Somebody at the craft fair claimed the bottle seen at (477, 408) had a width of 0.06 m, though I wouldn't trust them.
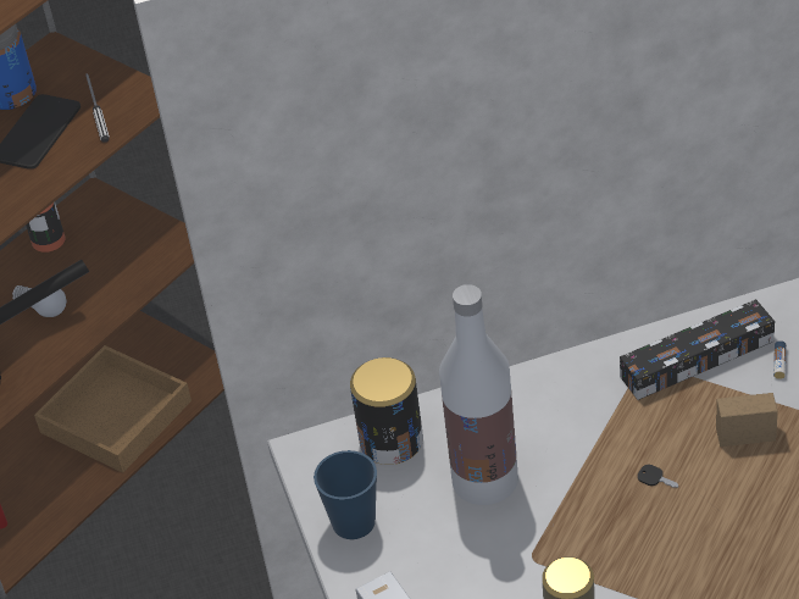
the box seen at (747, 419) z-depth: 2.33 m
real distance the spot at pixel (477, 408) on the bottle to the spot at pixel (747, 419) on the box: 0.33 m
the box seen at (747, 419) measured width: 0.07 m
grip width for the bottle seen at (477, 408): 0.07 m
